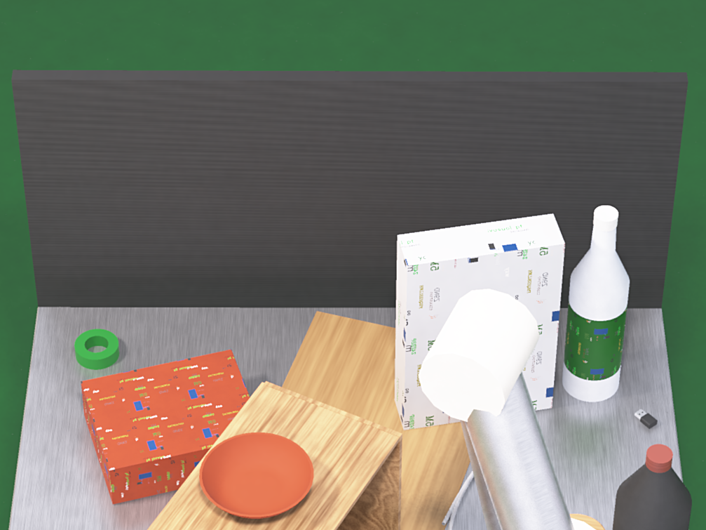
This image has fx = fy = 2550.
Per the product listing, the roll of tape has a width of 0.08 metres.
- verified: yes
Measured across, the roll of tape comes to 0.08 metres.
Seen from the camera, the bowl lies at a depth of 4.06 metres.
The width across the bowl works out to 0.18 metres.
